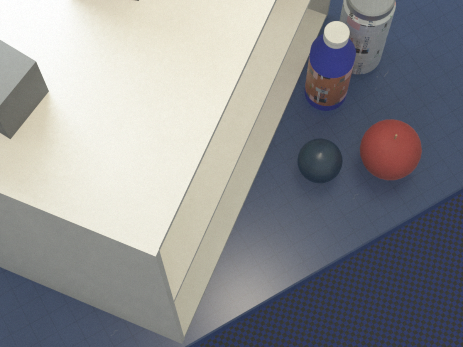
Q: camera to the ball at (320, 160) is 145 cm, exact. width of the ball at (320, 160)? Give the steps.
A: Distance from the camera = 145.0 cm (your figure)
Endpoints: (304, 176), (335, 145)
Apparent span = √((335 − 304)² + (176 − 145)²) = 44 px
Focal length ≈ 920 px
Actual span = distance from the camera × apparent span / focal length = 145.0 × 44 / 920 = 6.9 cm
